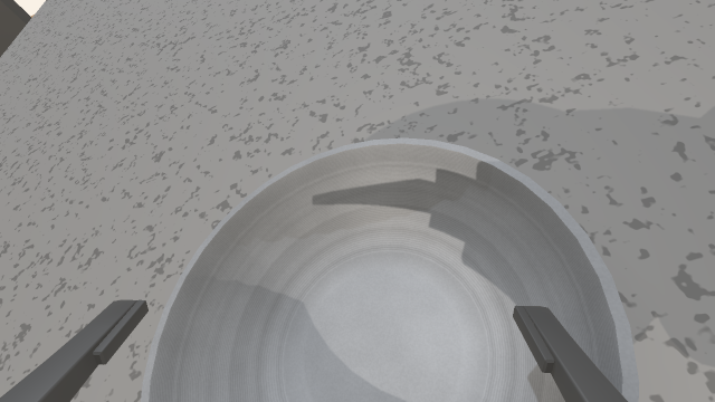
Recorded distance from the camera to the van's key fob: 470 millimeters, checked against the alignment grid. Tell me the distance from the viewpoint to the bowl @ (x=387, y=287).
151 millimeters
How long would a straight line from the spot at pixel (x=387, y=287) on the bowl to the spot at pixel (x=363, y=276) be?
12 millimeters
